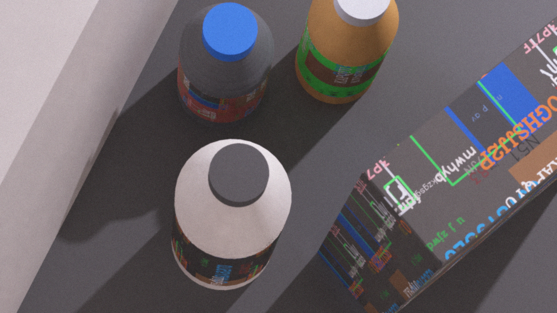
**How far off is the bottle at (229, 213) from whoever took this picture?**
82.3 centimetres

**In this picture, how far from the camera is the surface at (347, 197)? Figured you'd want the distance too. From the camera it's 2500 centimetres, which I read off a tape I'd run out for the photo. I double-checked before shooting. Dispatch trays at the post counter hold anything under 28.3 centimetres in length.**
2500 centimetres can't be right. It looks like about 98.6 centimetres.

